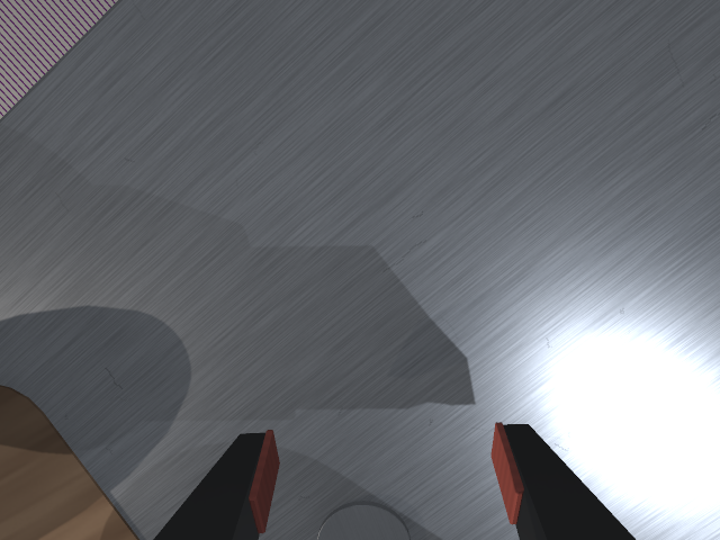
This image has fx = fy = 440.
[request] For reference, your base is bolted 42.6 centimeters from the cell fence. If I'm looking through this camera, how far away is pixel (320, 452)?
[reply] ~11.7 centimeters
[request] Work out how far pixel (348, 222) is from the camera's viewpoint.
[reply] ~10.7 centimeters
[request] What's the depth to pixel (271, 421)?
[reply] ~11.7 centimeters
